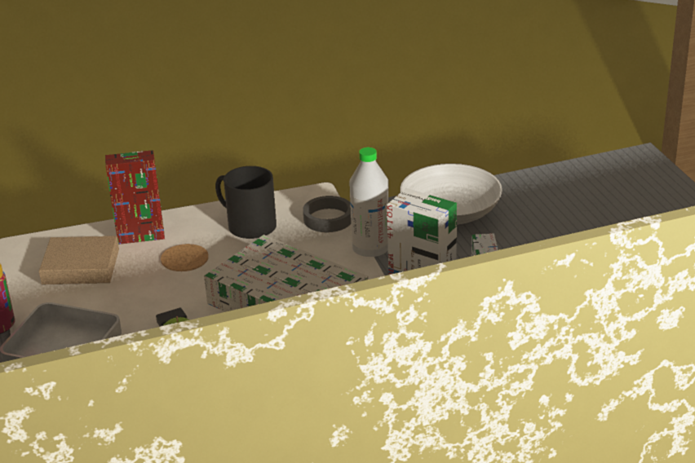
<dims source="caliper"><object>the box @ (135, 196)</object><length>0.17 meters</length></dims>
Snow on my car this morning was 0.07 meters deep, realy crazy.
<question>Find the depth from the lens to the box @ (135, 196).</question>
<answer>2.46 meters</answer>
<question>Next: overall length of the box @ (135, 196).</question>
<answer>0.17 meters</answer>
